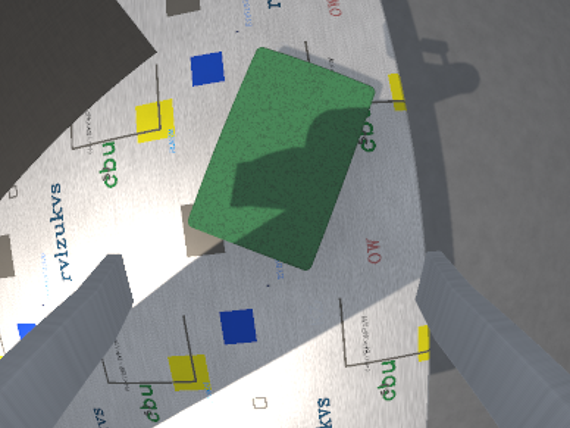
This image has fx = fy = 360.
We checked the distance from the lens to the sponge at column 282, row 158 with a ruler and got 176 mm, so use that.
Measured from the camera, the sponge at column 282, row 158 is 176 mm away.
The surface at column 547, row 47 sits 1167 mm from the camera.
